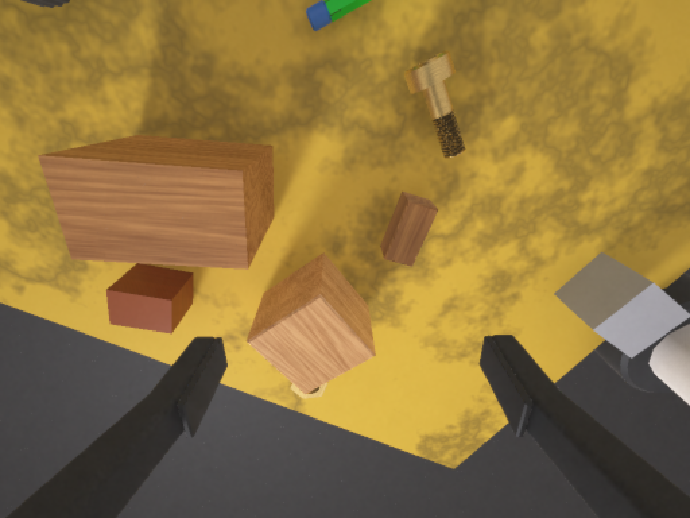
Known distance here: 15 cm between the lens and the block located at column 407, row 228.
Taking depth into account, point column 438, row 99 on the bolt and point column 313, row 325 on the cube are 10.5 cm apart.
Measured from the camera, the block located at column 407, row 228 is 15 cm away.
